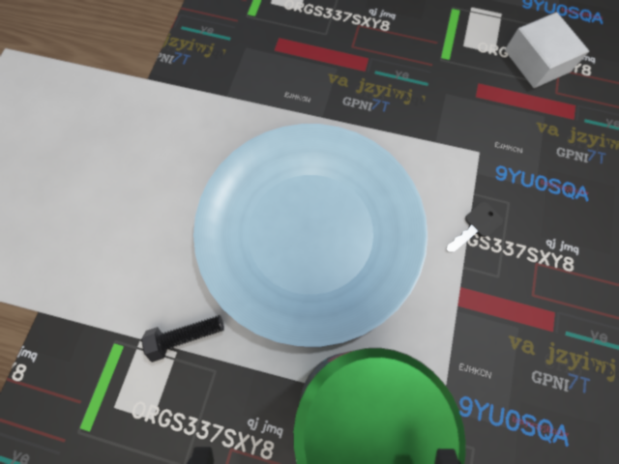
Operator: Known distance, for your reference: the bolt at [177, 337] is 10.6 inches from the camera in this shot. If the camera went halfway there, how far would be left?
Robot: 5.3 inches
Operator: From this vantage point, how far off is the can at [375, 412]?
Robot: 6.2 inches
